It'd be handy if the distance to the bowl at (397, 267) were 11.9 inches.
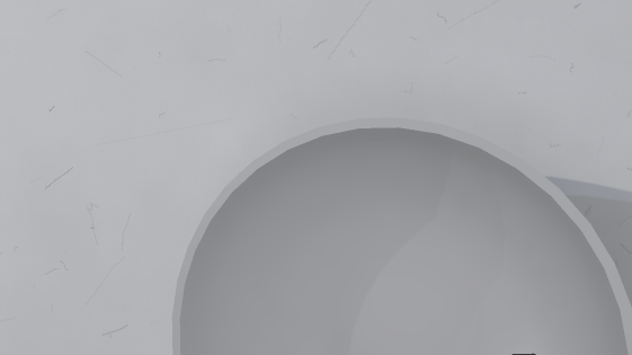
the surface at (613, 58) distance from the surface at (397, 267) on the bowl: 4 inches
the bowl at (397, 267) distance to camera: 9.6 inches
